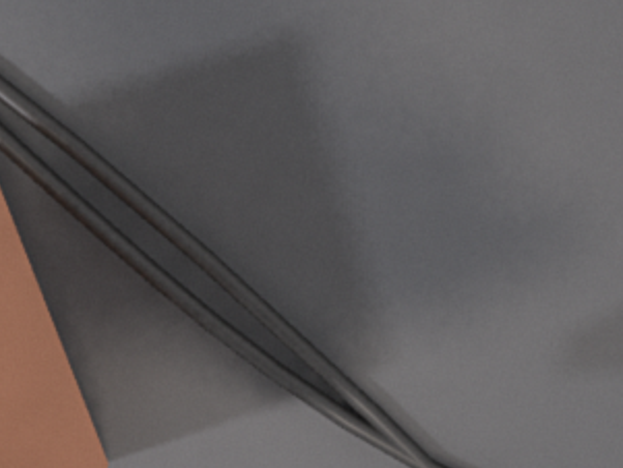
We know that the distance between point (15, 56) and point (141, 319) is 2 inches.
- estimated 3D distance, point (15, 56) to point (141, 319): 2 inches
